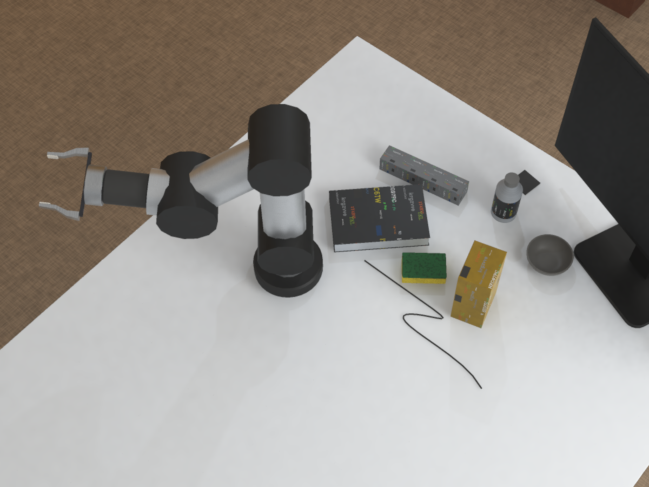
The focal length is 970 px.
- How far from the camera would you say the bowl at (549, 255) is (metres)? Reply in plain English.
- Roughly 2.03 m.
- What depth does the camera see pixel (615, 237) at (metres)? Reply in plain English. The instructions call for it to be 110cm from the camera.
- Close to 2.04 m.
